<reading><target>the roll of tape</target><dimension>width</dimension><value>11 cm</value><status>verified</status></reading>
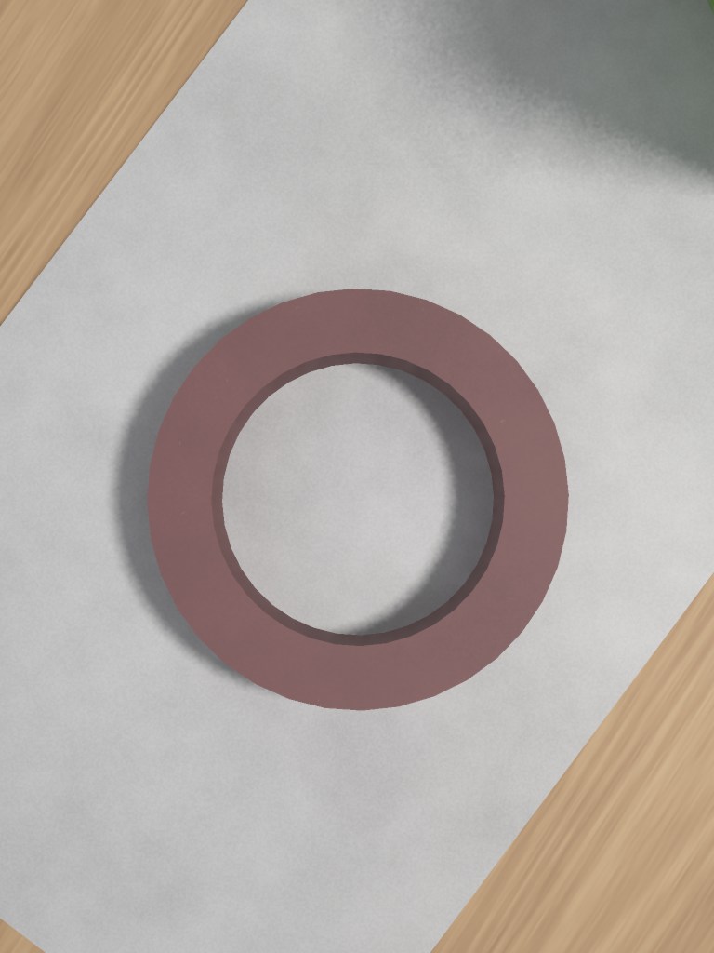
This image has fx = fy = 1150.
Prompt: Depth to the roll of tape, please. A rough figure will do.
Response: Approx. 30 cm.

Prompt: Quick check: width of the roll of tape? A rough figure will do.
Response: 11 cm.

